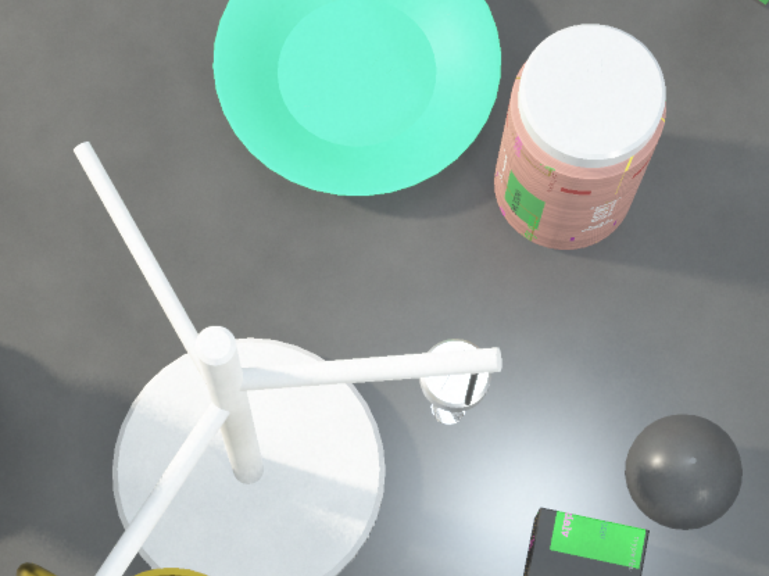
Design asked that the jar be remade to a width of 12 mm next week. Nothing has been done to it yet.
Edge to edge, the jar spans 68 mm.
